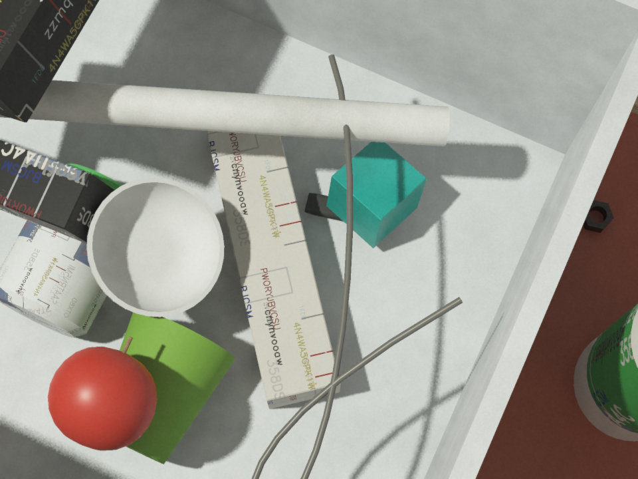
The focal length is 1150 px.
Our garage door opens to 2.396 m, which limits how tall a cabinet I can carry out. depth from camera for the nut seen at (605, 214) 0.806 m
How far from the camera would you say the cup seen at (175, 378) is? 0.713 m
